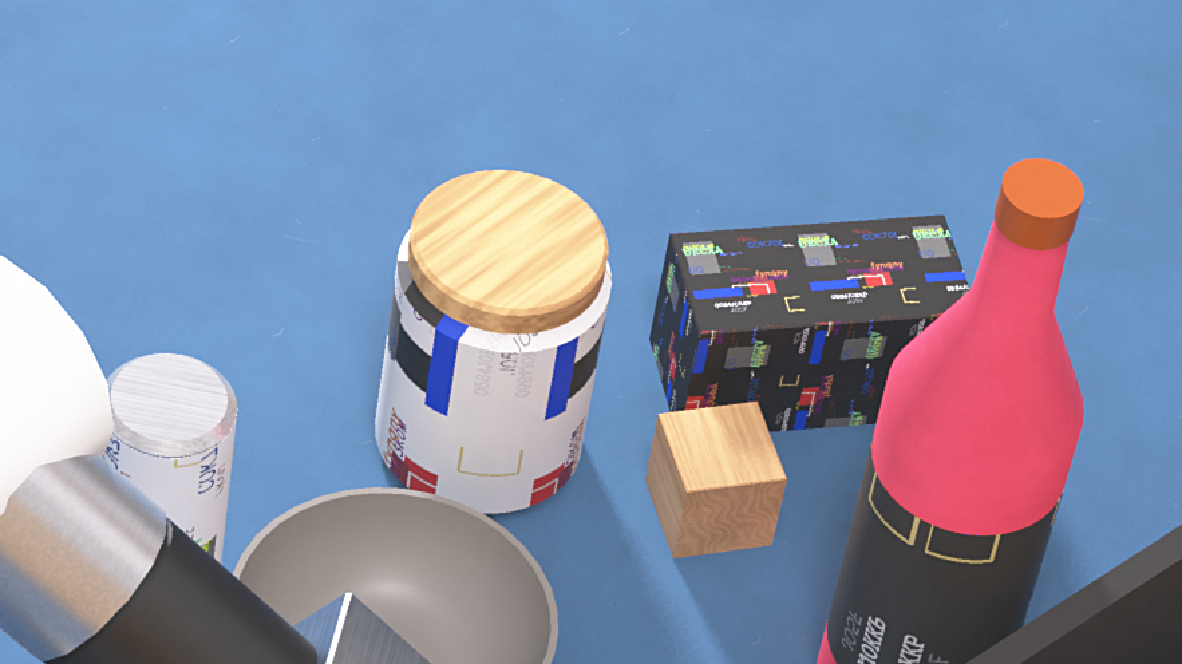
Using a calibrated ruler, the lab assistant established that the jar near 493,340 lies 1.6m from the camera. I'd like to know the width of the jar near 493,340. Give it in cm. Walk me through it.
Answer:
Distance from the camera = 160.0 cm (from the question)
Opposite edges: (390, 322), (597, 359)
Apparent size = √((597 - 390)² + (359 - 322)²) = 210 px
Focal length ≈ 5140 px
True size = distance from the camera × apparent size / focal length = 160.0 × 210 / 5140 = 6.5 cm
